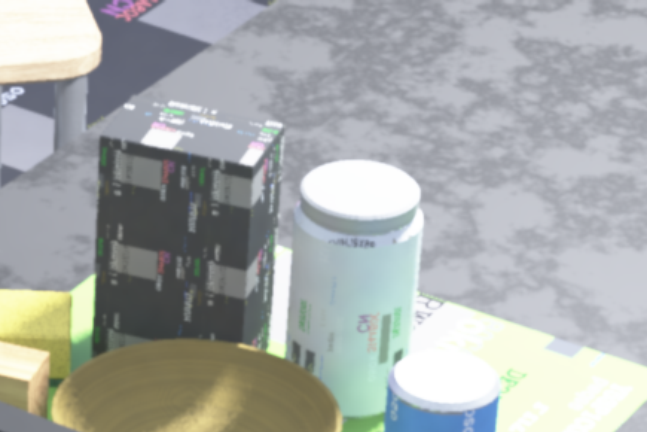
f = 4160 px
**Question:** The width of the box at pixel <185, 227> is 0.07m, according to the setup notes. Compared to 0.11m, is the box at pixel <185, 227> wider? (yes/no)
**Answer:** no

